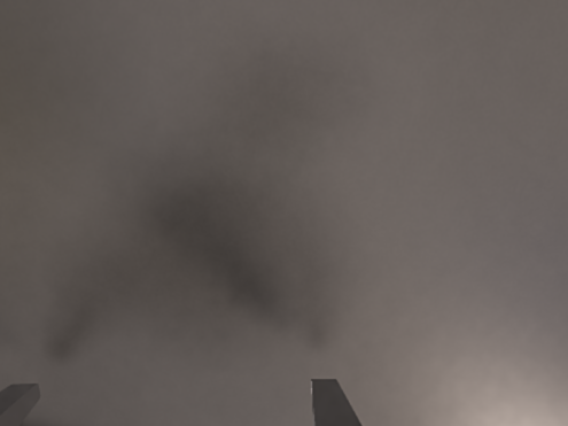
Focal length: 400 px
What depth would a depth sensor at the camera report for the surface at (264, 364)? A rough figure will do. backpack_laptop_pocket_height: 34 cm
10 cm
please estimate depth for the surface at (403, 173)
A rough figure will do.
9 cm
